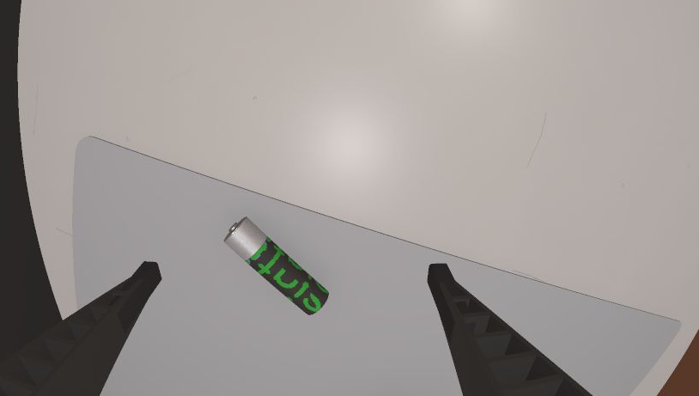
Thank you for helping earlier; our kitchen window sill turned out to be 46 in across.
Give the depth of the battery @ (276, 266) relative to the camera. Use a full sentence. The battery @ (276, 266) is at a depth of 5.6 in.
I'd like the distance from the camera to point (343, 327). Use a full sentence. Point (343, 327) has a depth from the camera of 6.7 in.
